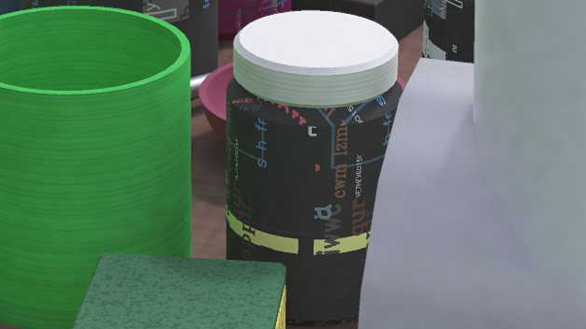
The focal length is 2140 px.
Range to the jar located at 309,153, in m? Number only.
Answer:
0.733
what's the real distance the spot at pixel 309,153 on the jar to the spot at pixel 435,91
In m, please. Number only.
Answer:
0.324
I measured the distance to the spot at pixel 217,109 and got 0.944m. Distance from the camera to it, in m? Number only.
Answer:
0.944
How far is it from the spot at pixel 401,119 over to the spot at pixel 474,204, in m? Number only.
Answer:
0.025
